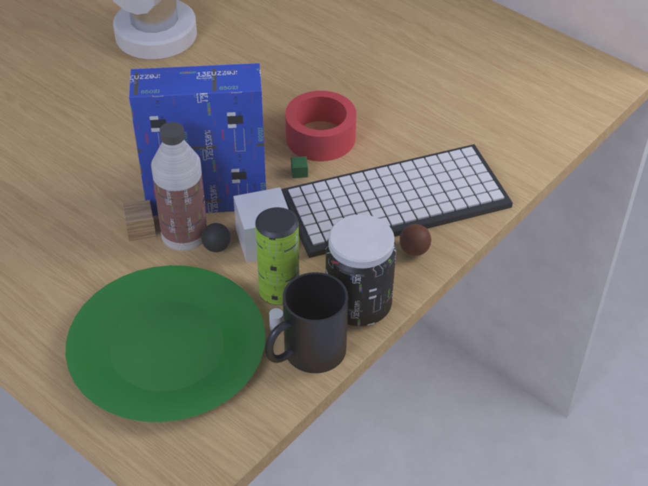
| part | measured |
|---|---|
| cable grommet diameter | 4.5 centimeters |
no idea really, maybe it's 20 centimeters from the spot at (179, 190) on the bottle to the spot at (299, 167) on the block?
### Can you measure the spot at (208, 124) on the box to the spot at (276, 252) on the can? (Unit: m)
0.2 m

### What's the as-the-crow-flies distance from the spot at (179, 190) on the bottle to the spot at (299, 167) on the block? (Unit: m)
0.23 m

